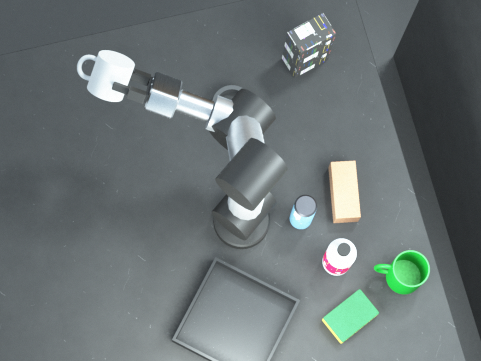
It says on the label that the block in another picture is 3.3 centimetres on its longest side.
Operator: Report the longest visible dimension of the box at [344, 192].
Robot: about 15 centimetres
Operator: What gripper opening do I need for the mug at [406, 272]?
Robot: about 10 centimetres
